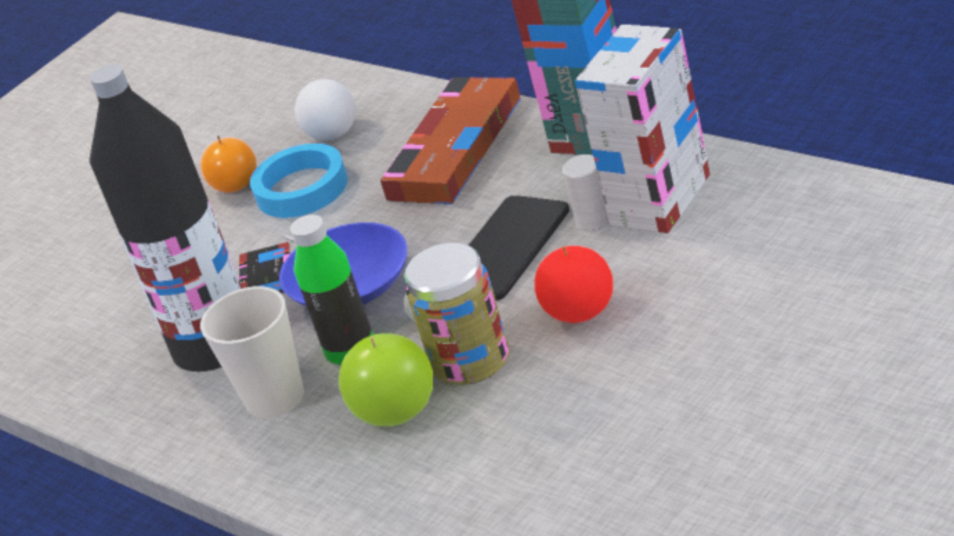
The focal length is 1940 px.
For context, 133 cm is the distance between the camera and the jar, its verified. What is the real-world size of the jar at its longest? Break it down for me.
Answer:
Distance from the camera ≈ 133.0 cm (your figure)
Edge pixels: (434, 246), (478, 380)
Apparent size = sqrt((478 - 434)^2 + (380 - 246)^2) = 141 px
Physical size = distance from the camera * apparent size / focal length = 133.0 * 141 / 1940 = 9.7 cm
